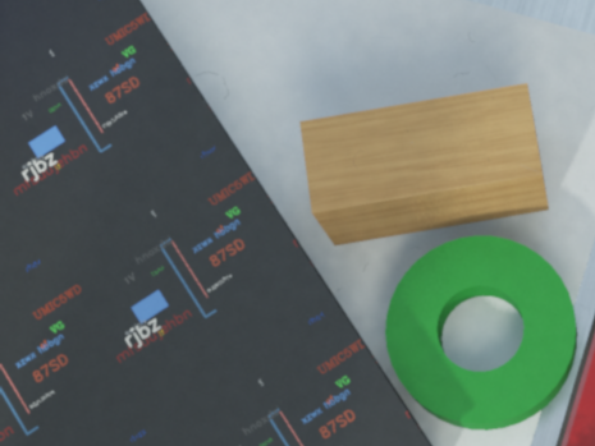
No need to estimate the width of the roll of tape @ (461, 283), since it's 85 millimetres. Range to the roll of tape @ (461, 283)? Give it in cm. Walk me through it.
Actual span = 8.5 cm, as given
Edges: (396, 375), (567, 290)
Span in the image = √((567 − 396)² + (375 − 290)²) = 191 px
Focal length ≈ 1840 px
Depth = focal length × actual span ÷ span in the image = 1840 × 8.5 ÷ 191 = 81.9 cm
